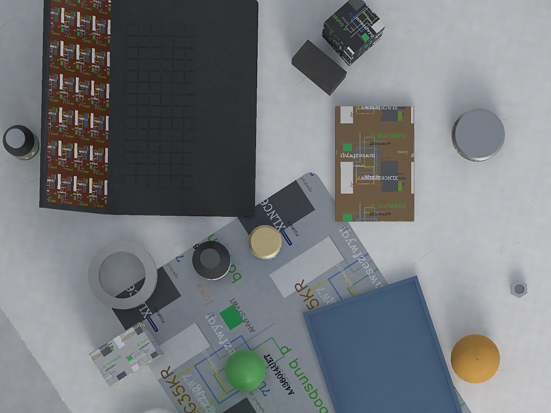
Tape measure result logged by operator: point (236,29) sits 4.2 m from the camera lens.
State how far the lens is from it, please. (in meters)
4.2 m

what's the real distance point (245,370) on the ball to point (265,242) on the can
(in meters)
~0.22 m

